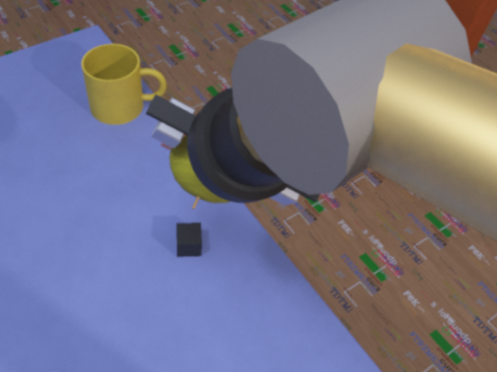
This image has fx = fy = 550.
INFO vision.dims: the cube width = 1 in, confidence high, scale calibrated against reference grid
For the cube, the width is 1 in.
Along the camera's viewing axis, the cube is 22.4 in out.
